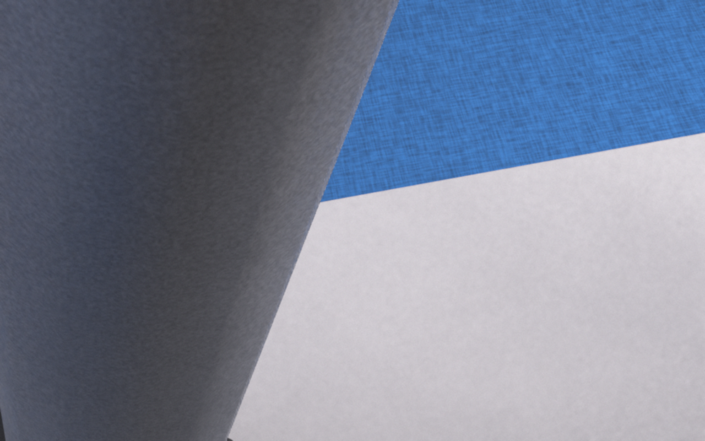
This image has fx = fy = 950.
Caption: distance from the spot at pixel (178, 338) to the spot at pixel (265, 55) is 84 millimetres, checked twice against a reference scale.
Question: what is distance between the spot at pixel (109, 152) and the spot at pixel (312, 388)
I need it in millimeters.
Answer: 428 millimetres

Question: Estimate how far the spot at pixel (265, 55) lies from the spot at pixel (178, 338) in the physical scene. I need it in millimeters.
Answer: 84 millimetres

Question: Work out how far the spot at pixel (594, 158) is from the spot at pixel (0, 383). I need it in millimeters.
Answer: 464 millimetres

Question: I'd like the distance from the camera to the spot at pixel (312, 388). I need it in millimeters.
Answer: 550 millimetres

